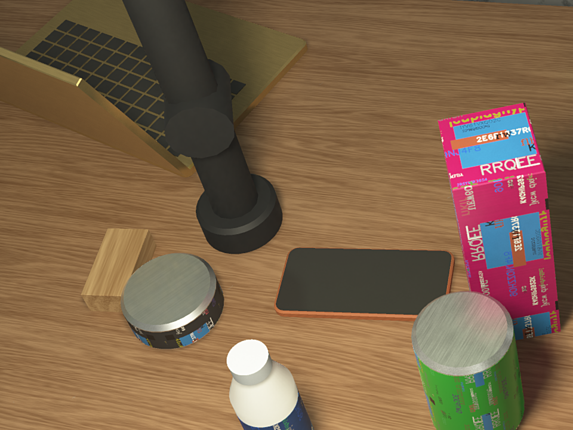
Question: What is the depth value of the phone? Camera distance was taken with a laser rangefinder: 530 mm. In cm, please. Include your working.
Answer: Depth ≈ 53.0 cm (from the question)
So the depth is 53.0 cm.
